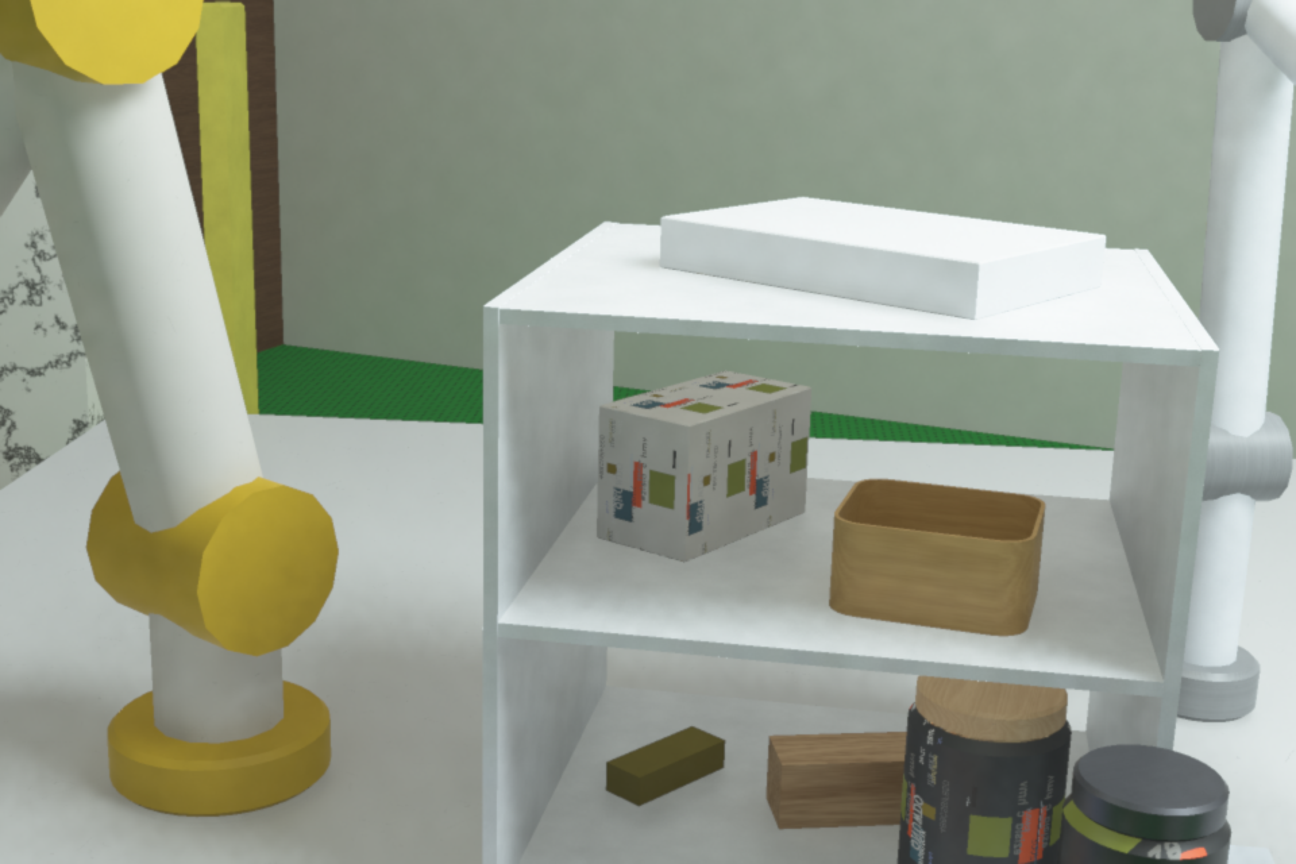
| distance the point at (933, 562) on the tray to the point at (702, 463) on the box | 14.8cm |
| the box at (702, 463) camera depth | 92.1cm |
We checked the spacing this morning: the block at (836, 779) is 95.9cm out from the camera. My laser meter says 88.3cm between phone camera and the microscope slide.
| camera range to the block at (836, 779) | 95.9cm |
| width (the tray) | 10cm |
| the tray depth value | 83.4cm |
